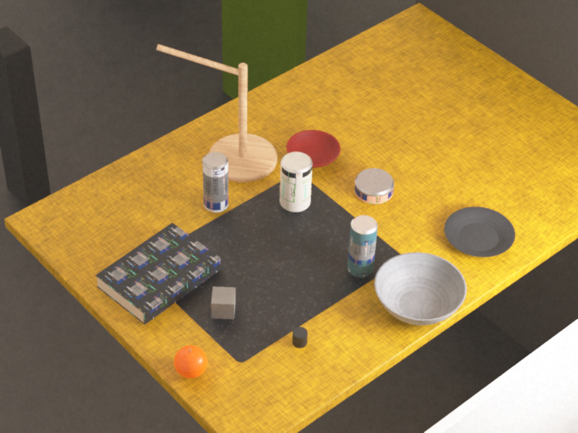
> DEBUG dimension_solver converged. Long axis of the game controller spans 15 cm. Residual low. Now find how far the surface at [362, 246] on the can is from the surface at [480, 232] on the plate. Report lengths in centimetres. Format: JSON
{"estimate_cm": 31}
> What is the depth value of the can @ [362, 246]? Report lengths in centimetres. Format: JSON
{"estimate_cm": 267}
